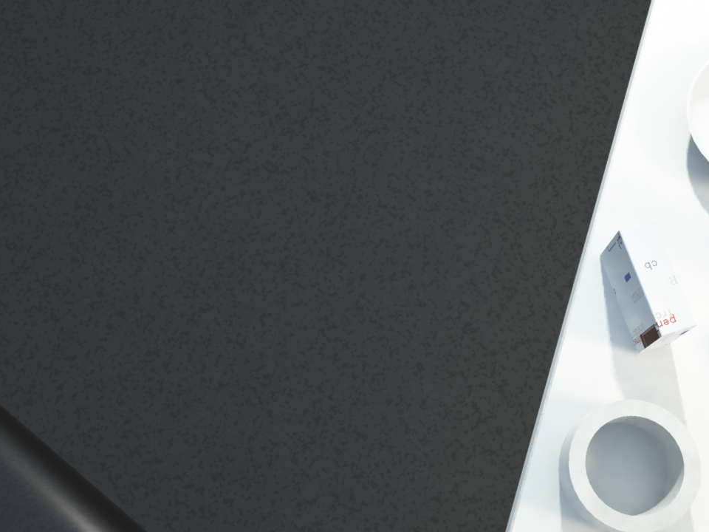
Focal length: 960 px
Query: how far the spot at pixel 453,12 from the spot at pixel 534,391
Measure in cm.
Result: Around 78 centimeters.
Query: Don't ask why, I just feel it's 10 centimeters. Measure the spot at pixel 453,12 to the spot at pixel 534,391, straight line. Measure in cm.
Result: My estimate is 78 centimeters.
